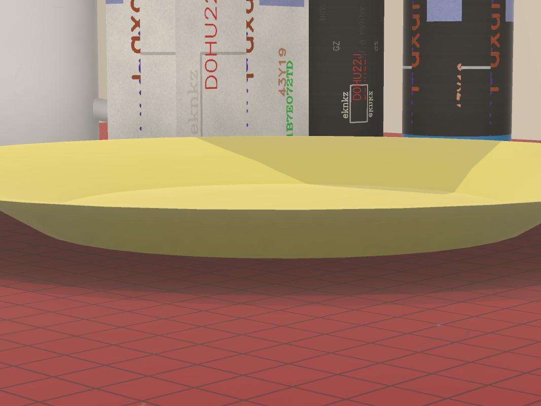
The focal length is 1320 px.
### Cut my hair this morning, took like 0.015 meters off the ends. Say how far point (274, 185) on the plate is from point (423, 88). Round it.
roughly 0.11 meters

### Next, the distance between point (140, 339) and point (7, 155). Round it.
roughly 0.22 meters

